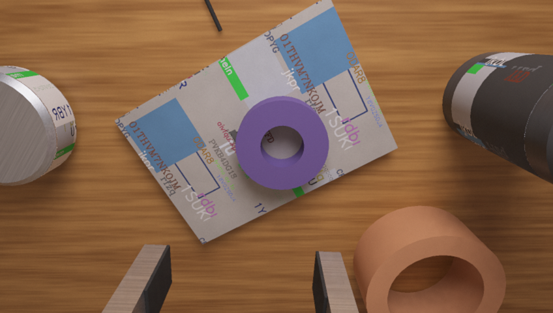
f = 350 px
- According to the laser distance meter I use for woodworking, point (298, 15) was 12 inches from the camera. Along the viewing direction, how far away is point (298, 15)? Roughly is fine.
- I'll go with the given 12 inches.
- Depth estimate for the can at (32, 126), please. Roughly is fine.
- That's 12 inches.
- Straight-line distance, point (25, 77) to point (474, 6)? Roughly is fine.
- It comes to 16 inches.
